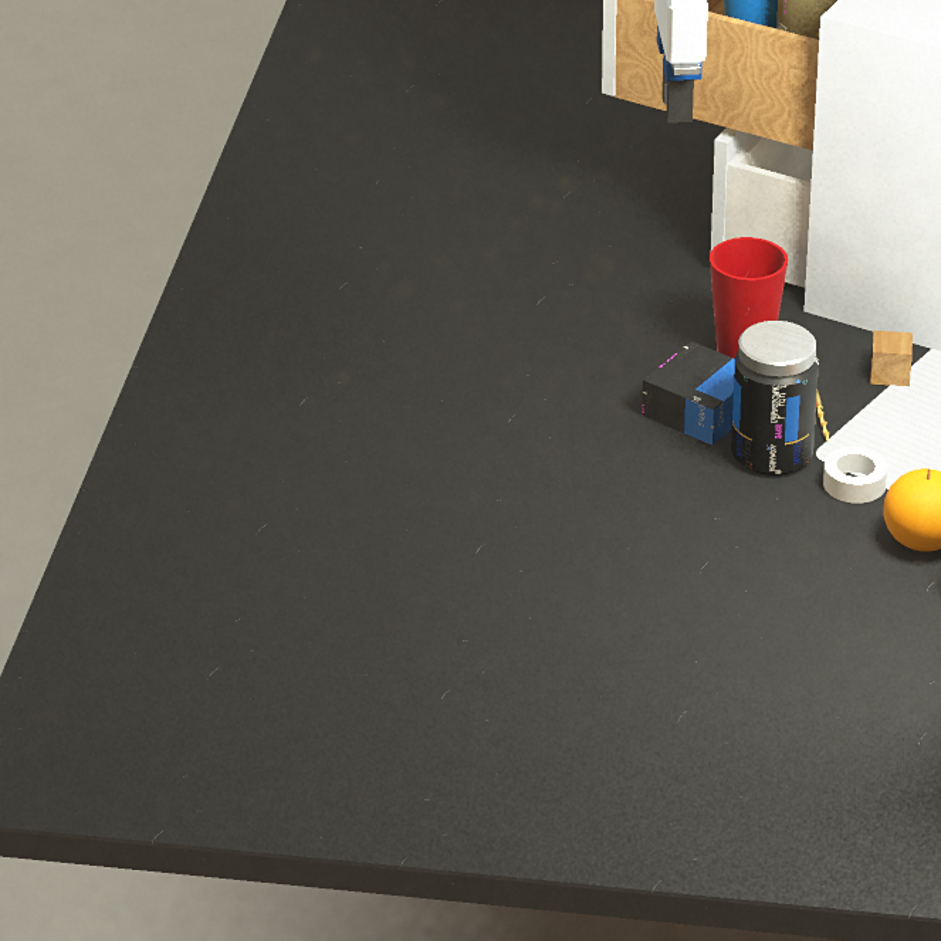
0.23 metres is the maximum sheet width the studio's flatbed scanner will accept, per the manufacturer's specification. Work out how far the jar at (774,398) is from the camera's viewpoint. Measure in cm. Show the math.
Actual size ≈ 12.7 cm
Opposite edges: (771, 474), (778, 321)
Apparent size = √((778 − 771)² + (474 − 321)²) = 153 px
Focal length ≈ 3200 px
Distance from the camera = focal length × actual size ÷ apparent size = 3200 × 12.7 ÷ 153 = 265.6 cm
